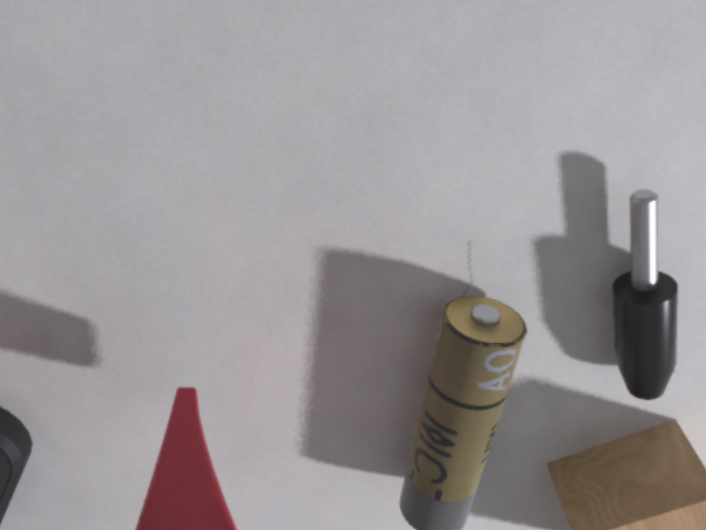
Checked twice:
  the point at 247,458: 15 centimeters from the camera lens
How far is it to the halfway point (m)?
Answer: 0.075 m.
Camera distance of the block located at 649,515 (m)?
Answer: ~0.135 m.
